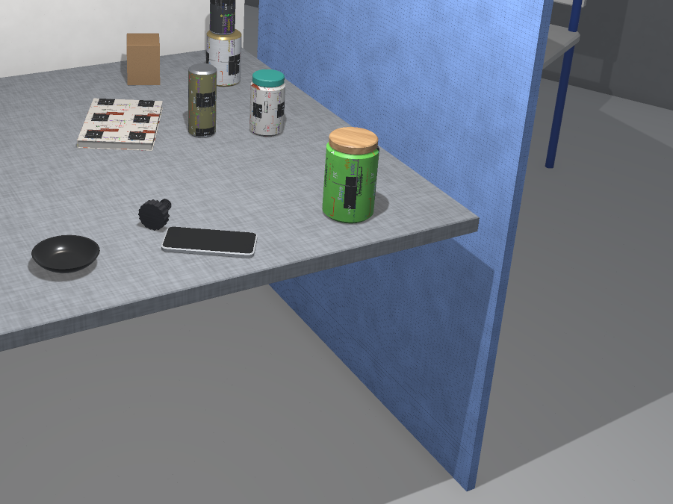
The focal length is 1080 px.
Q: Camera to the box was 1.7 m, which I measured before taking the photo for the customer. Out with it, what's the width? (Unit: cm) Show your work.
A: Depth ≈ 170.0 cm (your figure)
Opposite edges: (127, 58), (159, 58)
Size in pixels = 159 - 127 = 32 px
Real size = depth × size in pixels / focal length = 170.0 × 32 / 1080 = 5.0 cm
